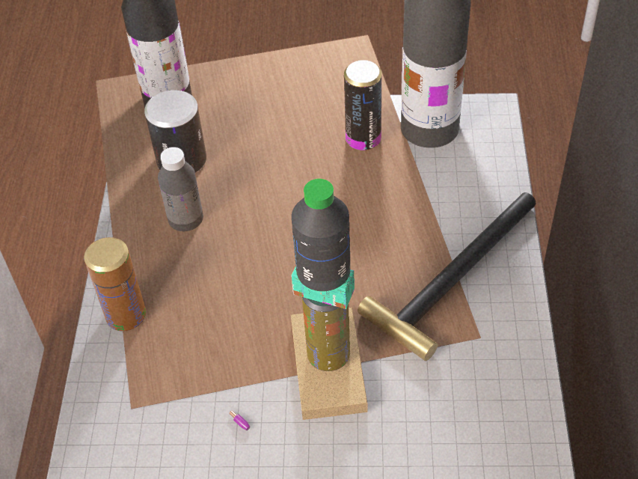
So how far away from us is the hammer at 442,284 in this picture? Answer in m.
1.318
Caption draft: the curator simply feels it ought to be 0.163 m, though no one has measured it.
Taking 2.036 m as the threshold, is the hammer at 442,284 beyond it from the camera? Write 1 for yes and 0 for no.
0
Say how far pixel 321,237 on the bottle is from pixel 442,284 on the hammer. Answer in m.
0.328
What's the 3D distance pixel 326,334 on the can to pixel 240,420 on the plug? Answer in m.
0.155
